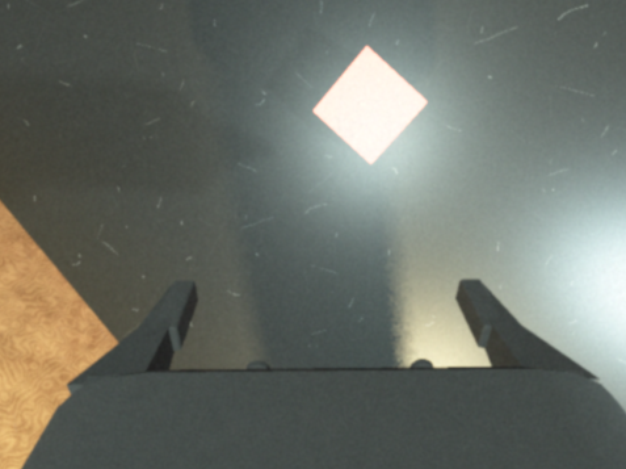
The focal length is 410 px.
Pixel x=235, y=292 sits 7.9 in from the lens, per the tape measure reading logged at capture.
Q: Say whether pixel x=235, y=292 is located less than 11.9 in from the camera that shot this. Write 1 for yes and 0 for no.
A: 1
